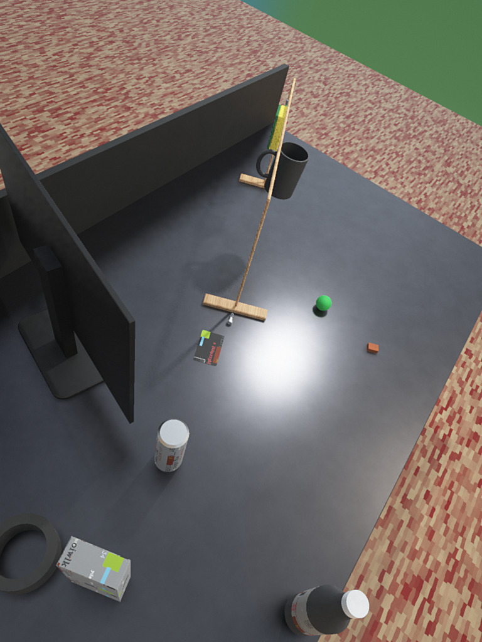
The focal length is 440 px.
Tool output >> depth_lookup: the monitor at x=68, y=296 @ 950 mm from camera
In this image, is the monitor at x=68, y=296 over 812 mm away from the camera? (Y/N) Y
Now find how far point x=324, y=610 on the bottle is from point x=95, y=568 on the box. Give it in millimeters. Straight line: 385 mm.
